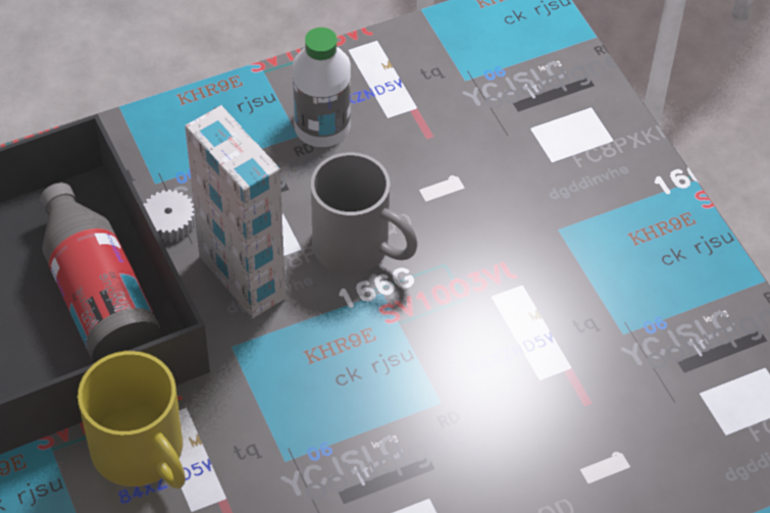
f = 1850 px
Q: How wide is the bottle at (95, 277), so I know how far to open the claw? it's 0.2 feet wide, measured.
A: 0.2 feet.
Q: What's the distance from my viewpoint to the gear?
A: 5.4 feet.
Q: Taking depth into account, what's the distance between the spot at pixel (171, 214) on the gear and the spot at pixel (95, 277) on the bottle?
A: 0.4 feet.
